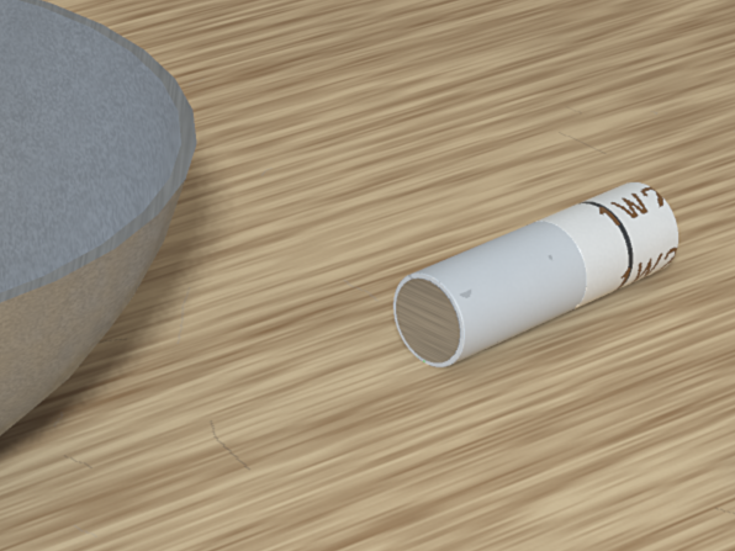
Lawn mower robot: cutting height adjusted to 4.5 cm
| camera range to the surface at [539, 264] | 68.3 cm |
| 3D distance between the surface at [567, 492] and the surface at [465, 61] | 22.5 cm |
